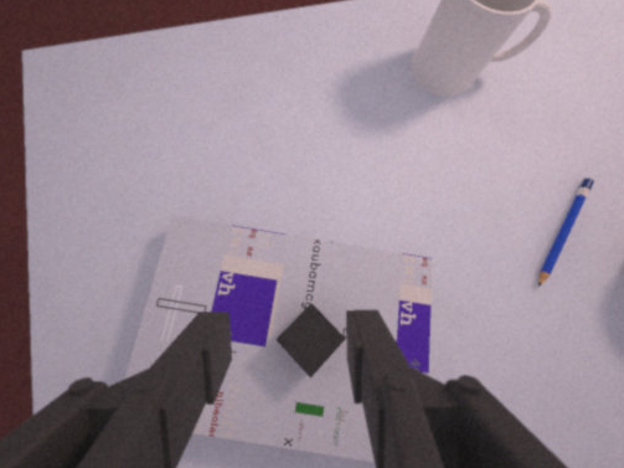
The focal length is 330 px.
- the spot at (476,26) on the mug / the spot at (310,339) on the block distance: 0.308 metres.
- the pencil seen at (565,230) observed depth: 0.343 metres.
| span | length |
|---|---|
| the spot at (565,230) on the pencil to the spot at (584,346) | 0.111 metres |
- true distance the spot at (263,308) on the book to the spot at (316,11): 0.363 metres.
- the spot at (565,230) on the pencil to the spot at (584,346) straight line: 0.111 metres.
